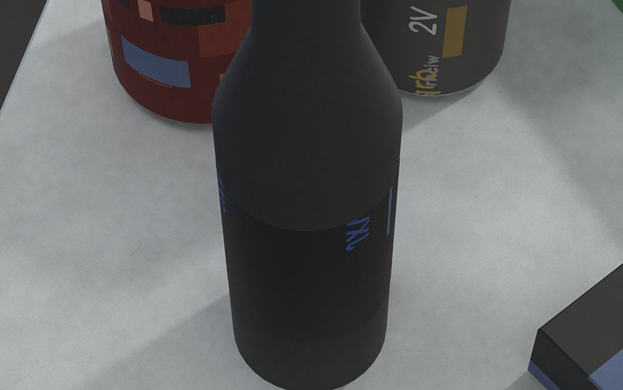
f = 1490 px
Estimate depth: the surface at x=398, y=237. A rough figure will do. 24 inches.
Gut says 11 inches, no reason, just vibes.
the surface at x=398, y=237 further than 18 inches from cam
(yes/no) Yes.
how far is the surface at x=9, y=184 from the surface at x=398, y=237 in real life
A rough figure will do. 6 inches.
